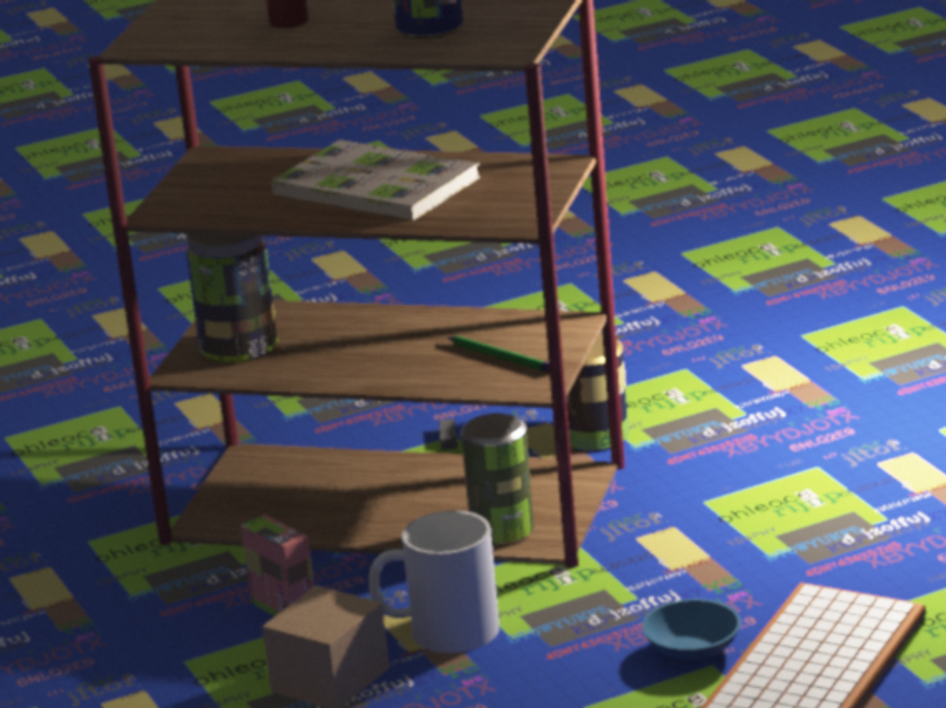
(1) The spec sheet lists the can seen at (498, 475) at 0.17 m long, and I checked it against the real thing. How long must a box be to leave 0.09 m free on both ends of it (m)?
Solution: 0.35 m
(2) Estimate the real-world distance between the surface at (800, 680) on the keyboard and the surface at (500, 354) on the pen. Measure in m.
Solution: about 0.63 m
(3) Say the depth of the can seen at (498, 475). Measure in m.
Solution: about 3.99 m
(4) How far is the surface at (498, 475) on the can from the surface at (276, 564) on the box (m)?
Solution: about 0.31 m
